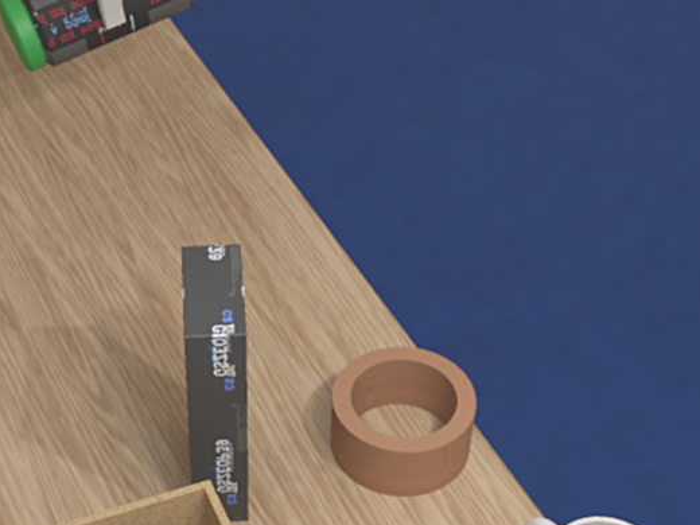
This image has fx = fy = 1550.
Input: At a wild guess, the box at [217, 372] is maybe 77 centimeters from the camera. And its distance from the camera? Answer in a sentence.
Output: The box at [217, 372] sits 97.1 centimeters from the camera.
